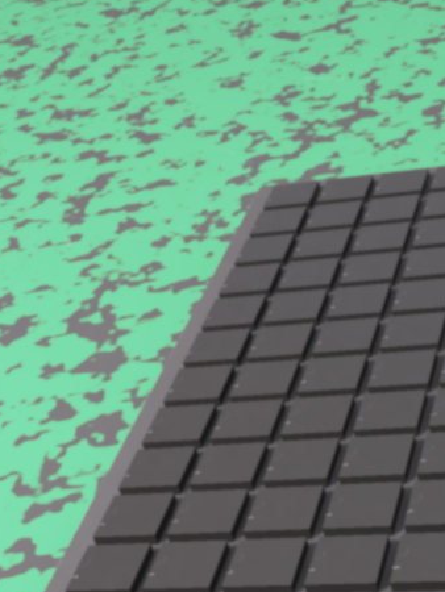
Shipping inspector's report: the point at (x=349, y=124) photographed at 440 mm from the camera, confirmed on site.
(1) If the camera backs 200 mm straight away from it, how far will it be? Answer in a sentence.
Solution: It works out to 640 mm.
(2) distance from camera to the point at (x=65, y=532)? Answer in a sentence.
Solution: The camera is 286 mm from the point at (x=65, y=532).
